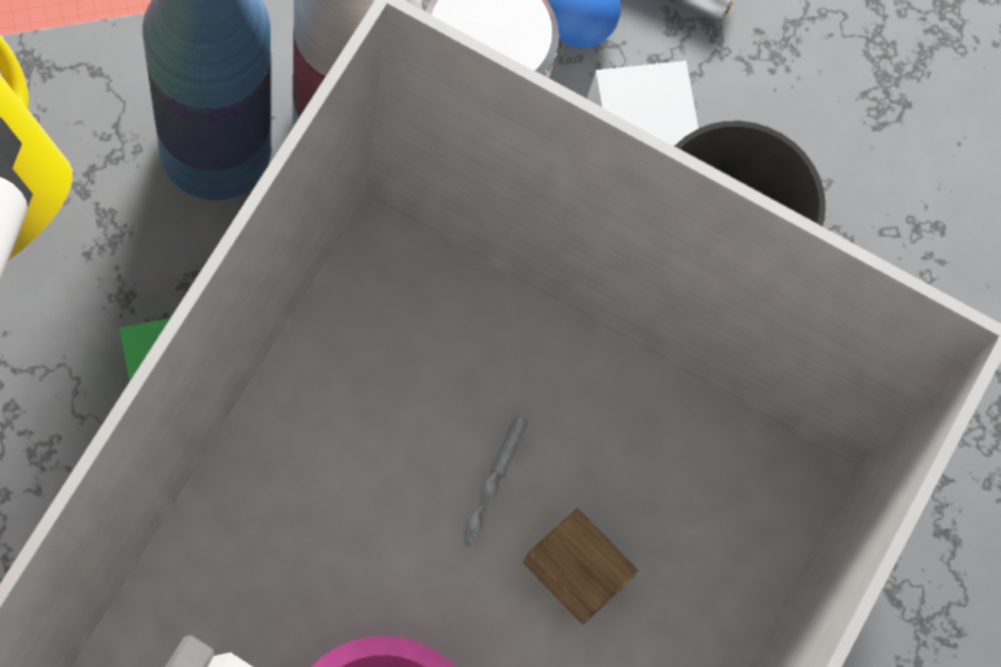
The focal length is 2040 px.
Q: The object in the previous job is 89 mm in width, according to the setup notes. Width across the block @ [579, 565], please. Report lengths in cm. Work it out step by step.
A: Distance from the camera ≈ 100.3 cm
Edge pixels: (549, 534), (611, 598)
Size in pixels = √((611 − 549)² + (598 − 534)²) = 89 px
Real size = distance from the camera × size in pixels ÷ focal length = 100.3 × 89 ÷ 2040 = 4.4 cm
